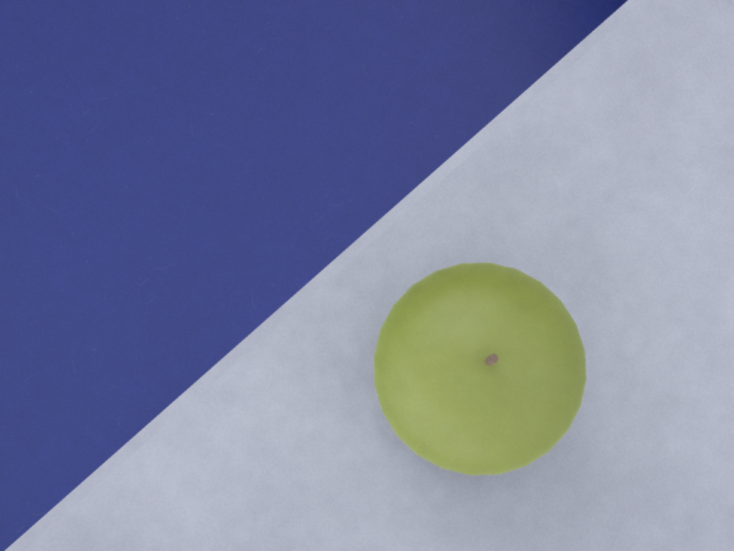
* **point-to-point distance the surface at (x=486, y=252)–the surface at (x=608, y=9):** 72.5cm
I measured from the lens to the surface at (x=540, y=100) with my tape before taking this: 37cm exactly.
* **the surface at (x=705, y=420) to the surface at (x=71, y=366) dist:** 71.4cm
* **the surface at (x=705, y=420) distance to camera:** 35.4cm
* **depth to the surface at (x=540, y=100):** 37cm
